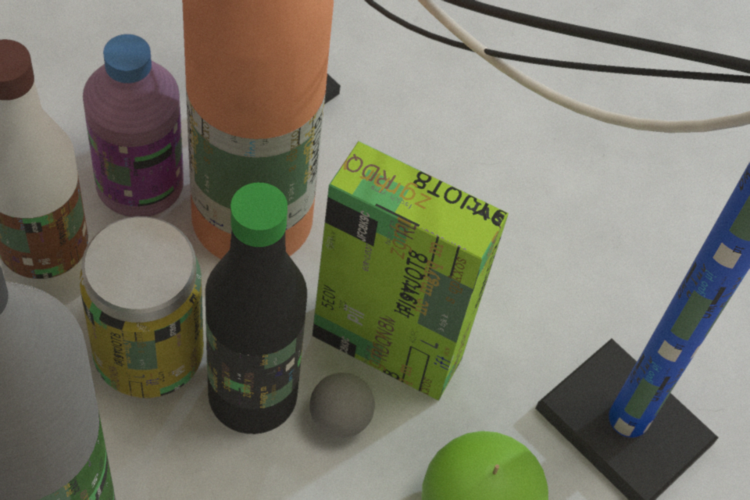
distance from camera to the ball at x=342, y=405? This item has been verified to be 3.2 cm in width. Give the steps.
True size = 3.2 cm (from the question)
Opposite edges: (310, 405), (374, 405)
Apparent size = 374 − 310 = 64 px
Focal length ≈ 1380 px
Distance from the camera = focal length × true size / apparent size = 1380 × 3.2 / 64 = 69.0 cm
